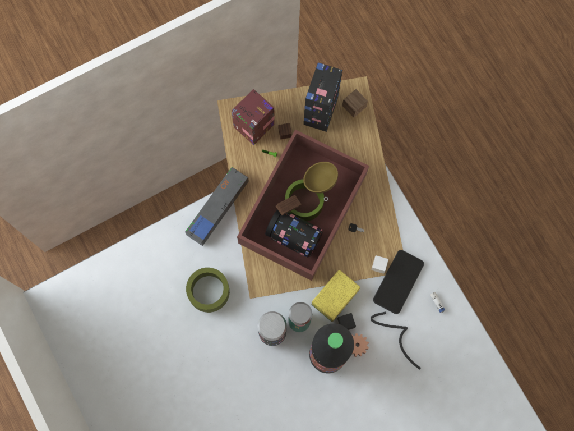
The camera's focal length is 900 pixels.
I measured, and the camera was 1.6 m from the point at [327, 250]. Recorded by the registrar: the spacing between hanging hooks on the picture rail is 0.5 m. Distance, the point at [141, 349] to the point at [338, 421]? 0.36 m
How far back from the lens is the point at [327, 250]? 1.6 m
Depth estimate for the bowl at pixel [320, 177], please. 1.61 m
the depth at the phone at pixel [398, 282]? 1.6 m
